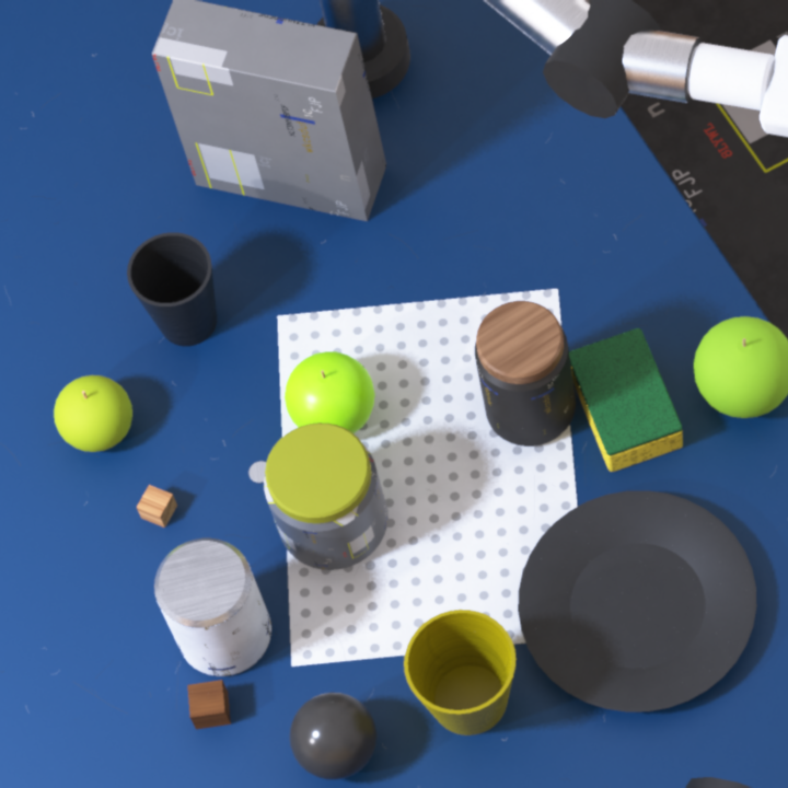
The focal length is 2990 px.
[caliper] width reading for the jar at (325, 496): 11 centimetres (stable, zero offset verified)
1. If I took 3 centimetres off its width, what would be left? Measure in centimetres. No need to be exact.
8 centimetres
